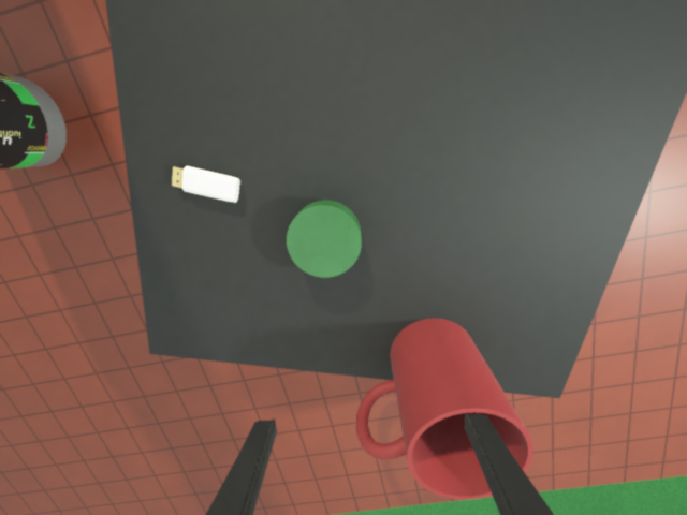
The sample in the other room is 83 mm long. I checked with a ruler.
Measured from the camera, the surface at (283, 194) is 245 mm away.
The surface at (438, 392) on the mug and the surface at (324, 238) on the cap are 128 mm apart.
